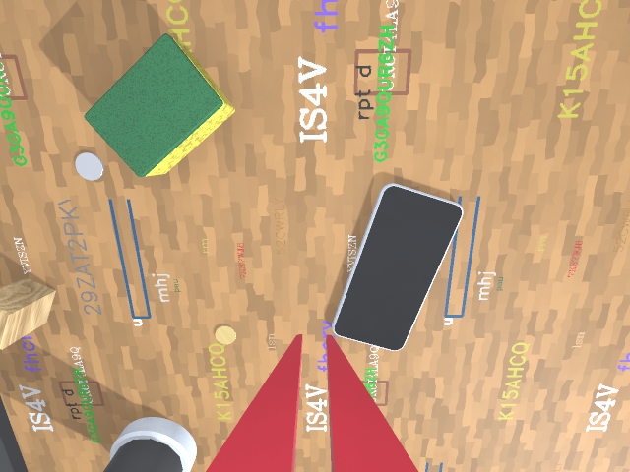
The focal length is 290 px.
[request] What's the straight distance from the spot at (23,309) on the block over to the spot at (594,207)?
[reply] 516 mm or so.
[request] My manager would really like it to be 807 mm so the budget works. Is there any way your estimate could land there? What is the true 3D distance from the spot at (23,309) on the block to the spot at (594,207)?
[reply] Around 516 mm.
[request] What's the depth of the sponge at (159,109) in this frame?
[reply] Looks like 208 mm.
